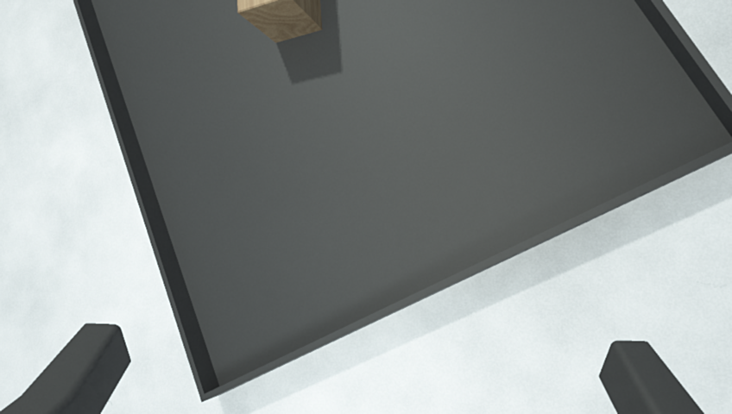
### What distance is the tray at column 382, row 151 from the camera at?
0.221 m

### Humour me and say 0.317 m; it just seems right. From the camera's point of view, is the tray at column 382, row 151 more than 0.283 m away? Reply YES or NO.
NO

